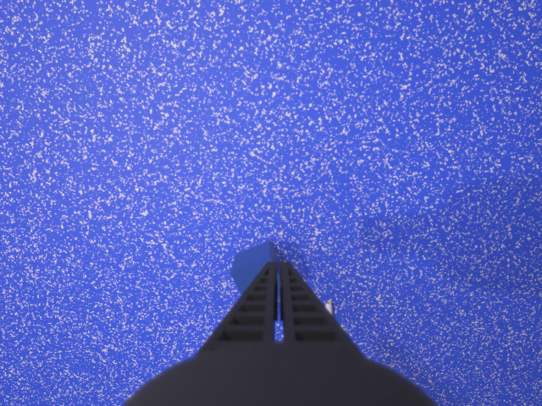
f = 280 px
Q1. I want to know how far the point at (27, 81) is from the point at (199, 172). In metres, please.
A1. 0.117 m.

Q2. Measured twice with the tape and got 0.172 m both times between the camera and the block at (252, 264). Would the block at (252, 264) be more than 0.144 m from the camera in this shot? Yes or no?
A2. Yes.

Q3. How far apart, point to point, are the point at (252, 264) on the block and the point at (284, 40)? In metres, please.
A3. 0.134 m.

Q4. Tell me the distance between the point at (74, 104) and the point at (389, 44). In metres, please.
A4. 0.194 m.

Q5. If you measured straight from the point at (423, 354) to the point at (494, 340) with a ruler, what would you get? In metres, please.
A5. 0.055 m.

